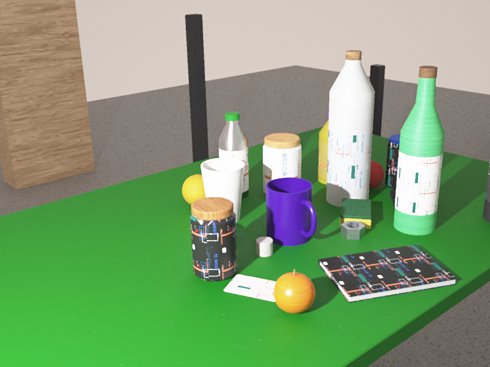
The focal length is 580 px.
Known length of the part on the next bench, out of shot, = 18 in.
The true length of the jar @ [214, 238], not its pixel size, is 5.3 in.
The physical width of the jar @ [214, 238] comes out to 2.8 in.
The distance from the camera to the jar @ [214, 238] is 35.3 in.
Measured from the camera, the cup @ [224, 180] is 42.7 in away.
